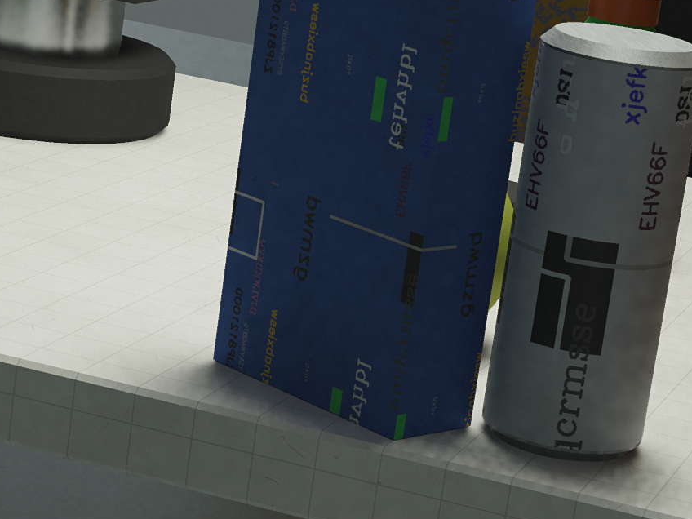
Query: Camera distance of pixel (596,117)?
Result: Close to 775 mm.
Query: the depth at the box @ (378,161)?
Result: I'd estimate 794 mm.
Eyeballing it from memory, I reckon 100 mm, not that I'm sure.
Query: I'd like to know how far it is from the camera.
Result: Its depth is about 794 mm.
